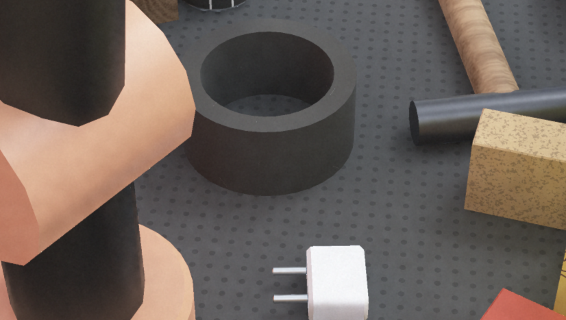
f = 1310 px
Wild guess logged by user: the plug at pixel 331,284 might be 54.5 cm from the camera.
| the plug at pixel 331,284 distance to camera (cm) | 66.3 |
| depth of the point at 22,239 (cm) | 53.4 |
